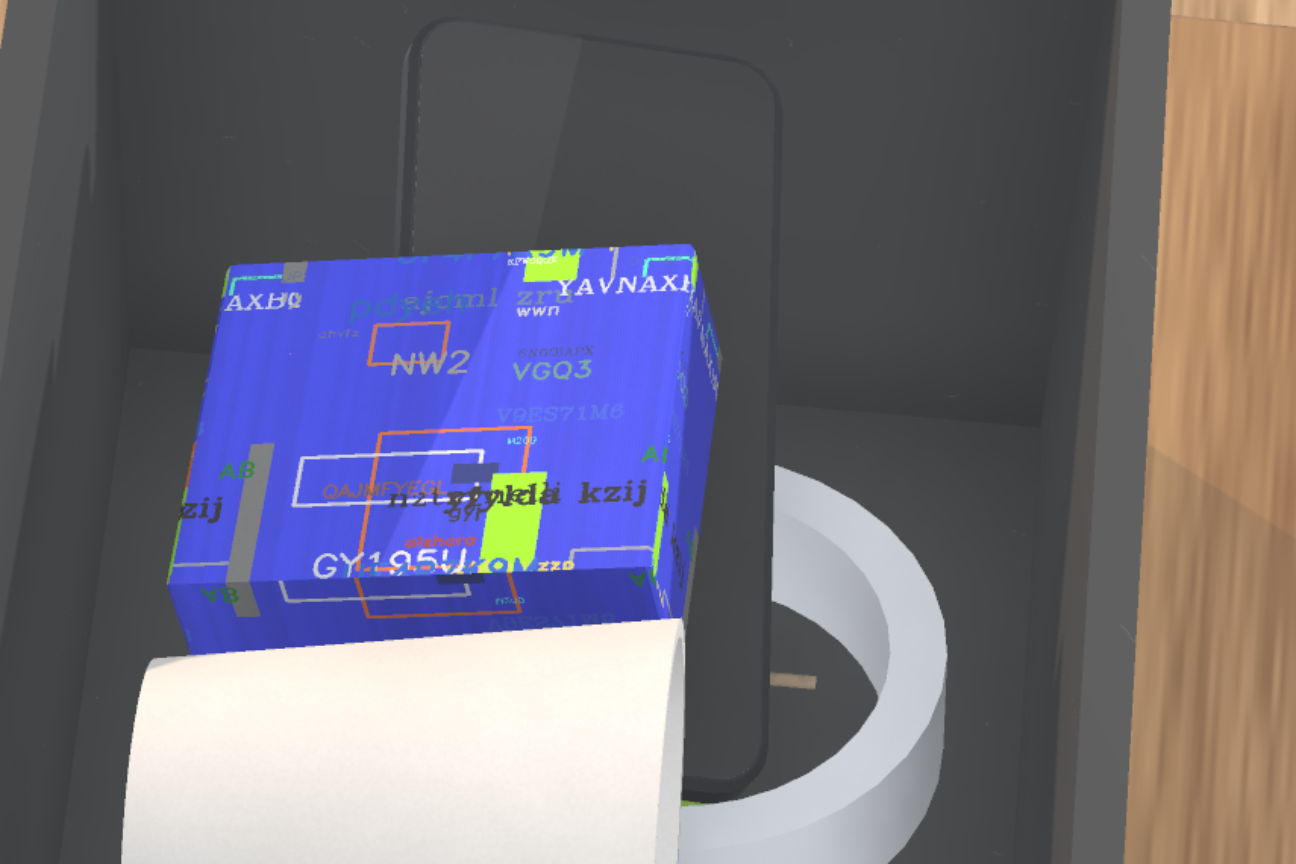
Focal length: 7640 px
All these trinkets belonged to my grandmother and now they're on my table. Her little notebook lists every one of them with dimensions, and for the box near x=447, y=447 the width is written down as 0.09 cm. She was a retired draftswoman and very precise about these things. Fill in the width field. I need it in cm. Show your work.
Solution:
0.09 cm can't be right, so I'll go by the picture.
Depth ~ 132.8 cm
Edge pixels: (192, 460), (711, 437)
Apparent size = sqrt((711 - 192)**2 + (460 - 437)**2) = 520 px
Physical size = depth * apparent size / focal length = 132.8 * 520 / 7640 = 9.0 cm
